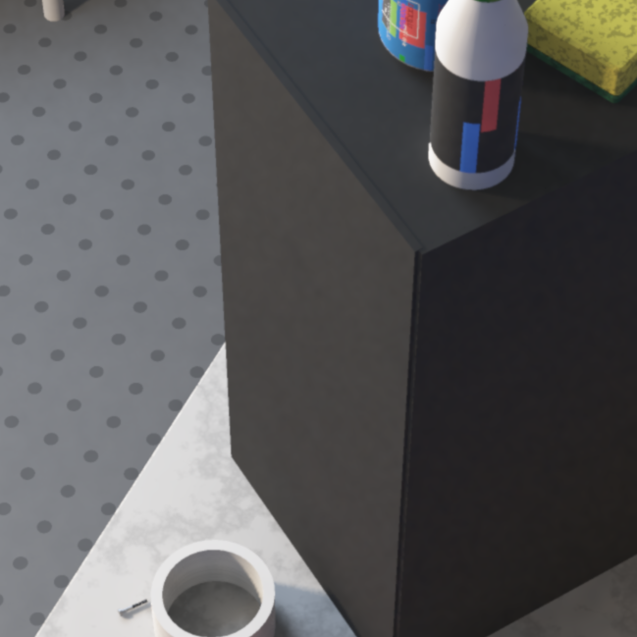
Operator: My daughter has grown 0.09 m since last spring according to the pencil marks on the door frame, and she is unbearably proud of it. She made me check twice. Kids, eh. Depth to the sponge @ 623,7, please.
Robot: 1.45 m
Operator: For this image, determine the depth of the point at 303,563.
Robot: 1.88 m
